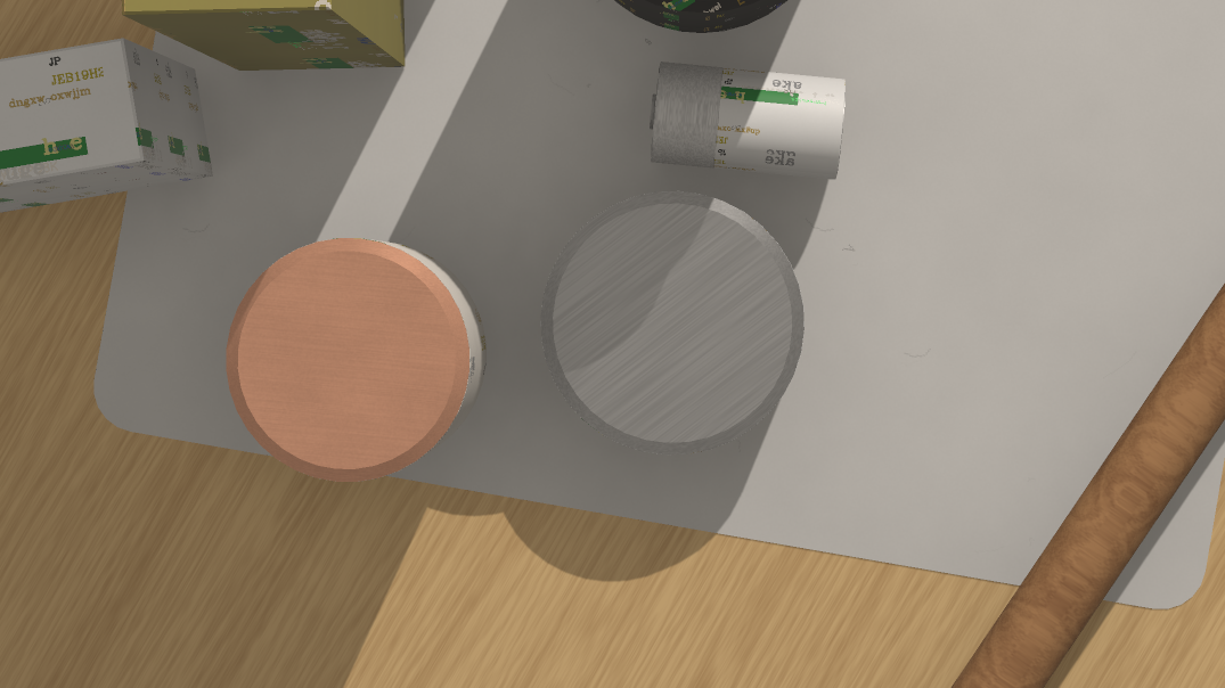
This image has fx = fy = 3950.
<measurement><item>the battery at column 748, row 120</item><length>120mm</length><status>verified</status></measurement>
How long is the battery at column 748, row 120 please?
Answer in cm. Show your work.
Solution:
True span ≈ 12.0 cm (given)
Answer: 12.0 cm
